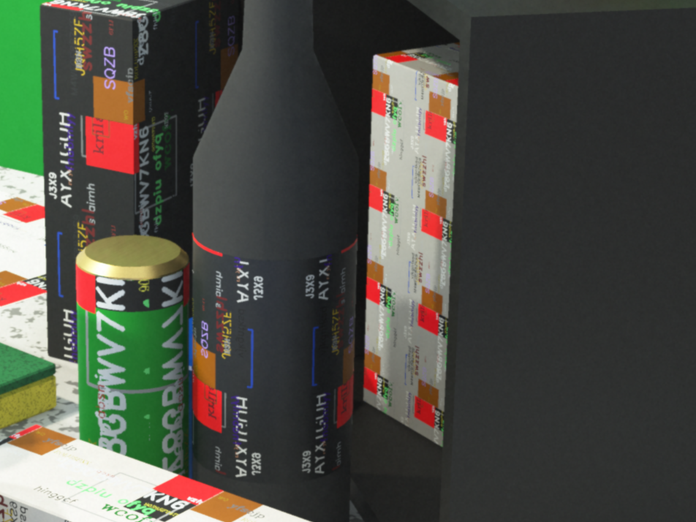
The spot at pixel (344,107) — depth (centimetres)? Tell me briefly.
About 129.3 cm.
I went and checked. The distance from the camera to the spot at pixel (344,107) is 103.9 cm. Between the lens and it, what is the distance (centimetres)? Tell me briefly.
No need to estimate: it's 103.9 cm.
